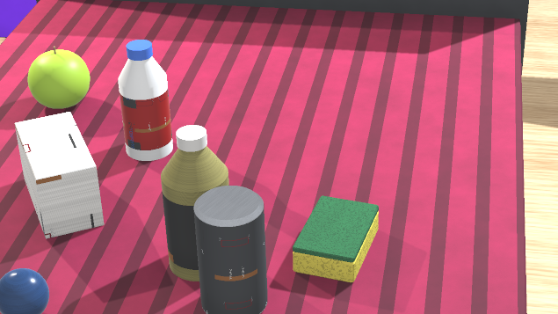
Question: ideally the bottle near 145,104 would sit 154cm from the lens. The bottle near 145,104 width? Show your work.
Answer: Distance from the camera: about 129.6 cm
Edge pixels: (121, 102), (168, 97)
Size in pixels = sqrt((168 - 121)^2 + (102 - 97)^2) = 47 px
Focal length: about 1090 px
Actual size = distance from the camera * size in pixels / focal length = 129.6 * 47 / 1090 = 5.6 cm
